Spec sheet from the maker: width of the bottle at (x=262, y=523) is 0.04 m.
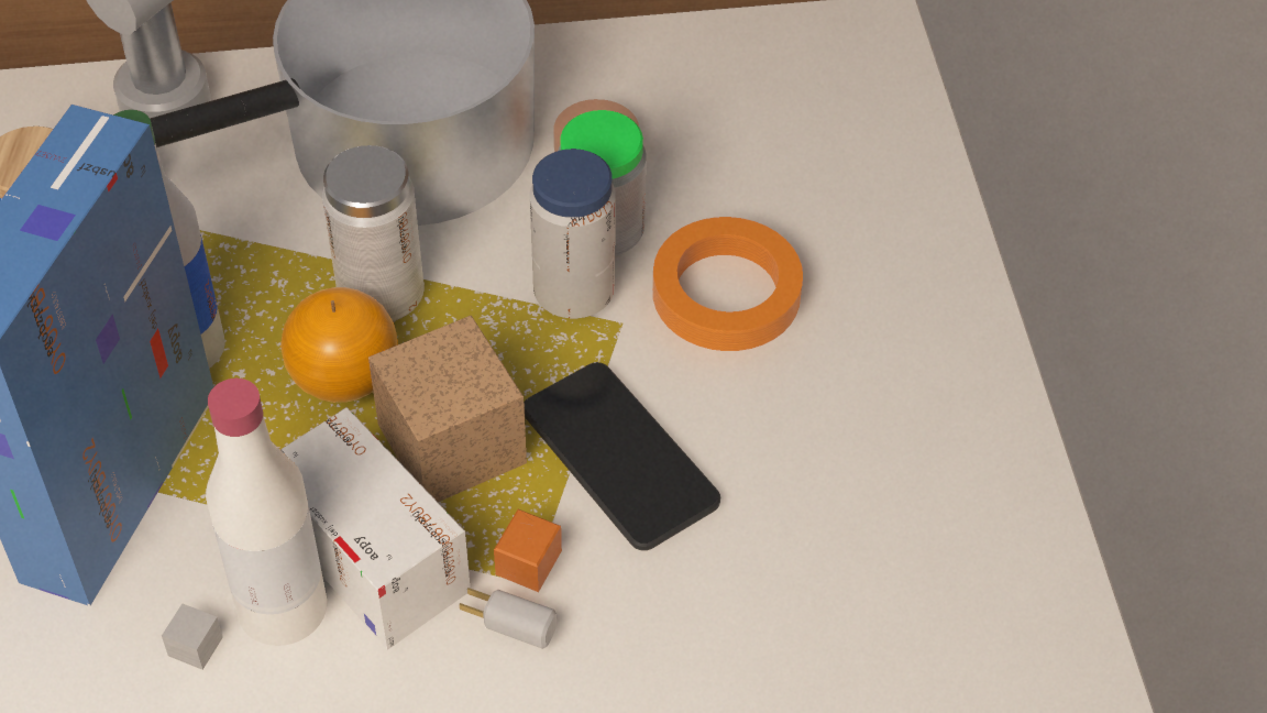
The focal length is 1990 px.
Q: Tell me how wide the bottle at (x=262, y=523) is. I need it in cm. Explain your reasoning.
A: Actual span ≈ 4.0 cm (from the question)
Answer: 4.0 cm
